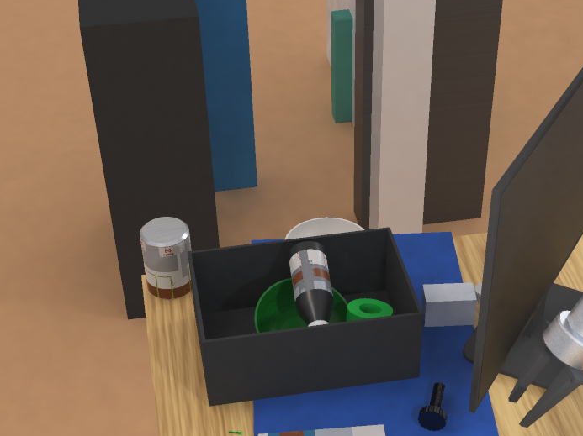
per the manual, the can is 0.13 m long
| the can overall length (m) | 0.13 |
